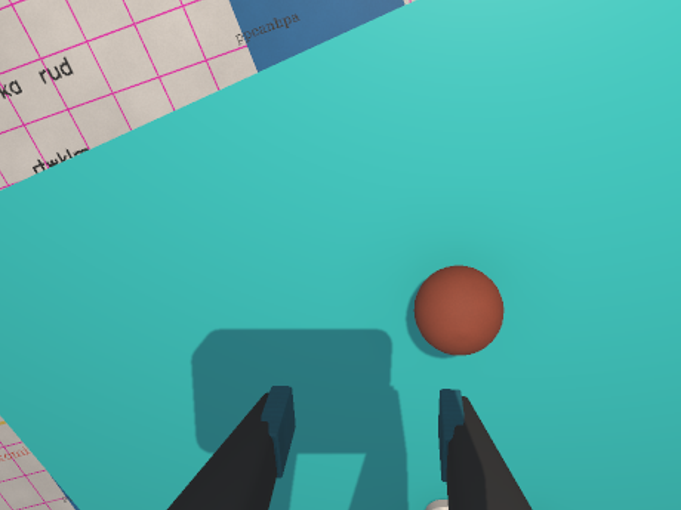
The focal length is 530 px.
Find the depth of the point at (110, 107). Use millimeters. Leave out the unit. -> 234
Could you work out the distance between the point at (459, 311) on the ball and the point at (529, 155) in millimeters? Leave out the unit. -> 75
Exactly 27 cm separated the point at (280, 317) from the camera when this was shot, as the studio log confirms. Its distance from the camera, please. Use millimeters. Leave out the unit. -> 270
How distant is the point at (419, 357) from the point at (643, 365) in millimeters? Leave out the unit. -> 116
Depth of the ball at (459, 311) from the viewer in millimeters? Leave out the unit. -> 215
